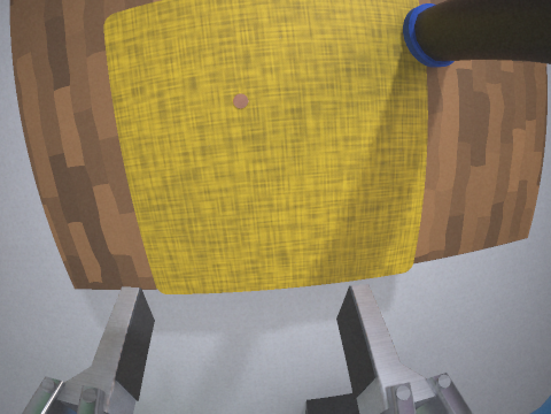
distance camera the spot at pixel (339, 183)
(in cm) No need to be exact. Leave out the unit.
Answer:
39
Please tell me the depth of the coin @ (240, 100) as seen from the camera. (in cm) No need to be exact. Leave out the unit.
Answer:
34
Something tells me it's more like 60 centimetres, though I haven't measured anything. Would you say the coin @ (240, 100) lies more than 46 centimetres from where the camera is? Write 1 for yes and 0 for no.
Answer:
0
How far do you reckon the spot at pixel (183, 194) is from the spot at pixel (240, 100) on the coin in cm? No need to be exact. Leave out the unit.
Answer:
15
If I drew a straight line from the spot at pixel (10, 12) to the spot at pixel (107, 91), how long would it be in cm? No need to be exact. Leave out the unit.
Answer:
25
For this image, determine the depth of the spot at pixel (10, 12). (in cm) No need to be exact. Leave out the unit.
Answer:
25
